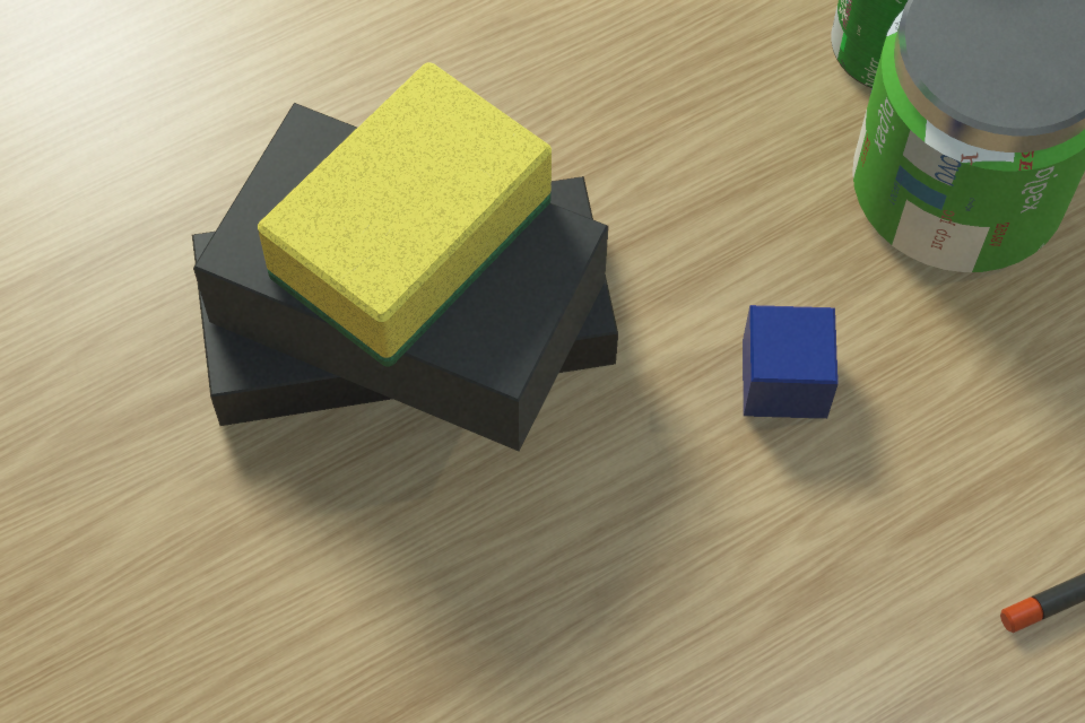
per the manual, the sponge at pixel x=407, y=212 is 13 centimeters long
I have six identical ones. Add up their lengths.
Going by the figure you gave, it's 78 centimeters.
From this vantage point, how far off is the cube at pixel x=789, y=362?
That's 102 centimeters.
